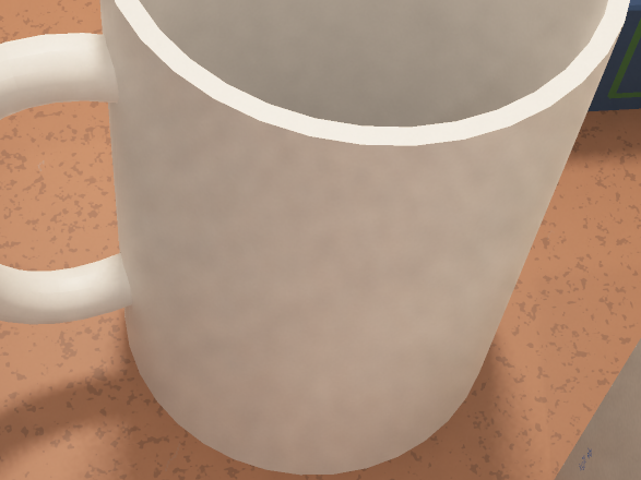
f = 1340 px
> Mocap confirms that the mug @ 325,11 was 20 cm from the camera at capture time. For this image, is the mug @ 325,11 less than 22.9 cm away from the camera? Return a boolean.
True
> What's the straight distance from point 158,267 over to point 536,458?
About 7.2 cm
